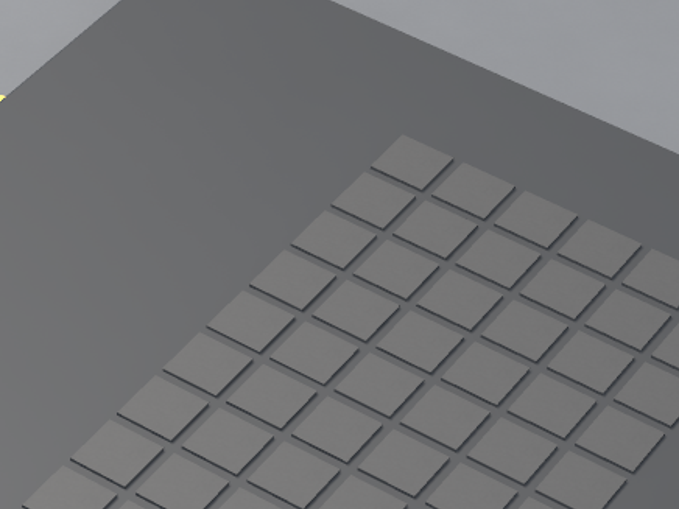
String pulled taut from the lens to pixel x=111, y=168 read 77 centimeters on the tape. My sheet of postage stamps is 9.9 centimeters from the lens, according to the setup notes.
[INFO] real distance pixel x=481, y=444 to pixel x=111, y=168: 12 centimeters
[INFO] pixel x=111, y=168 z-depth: 77 centimeters
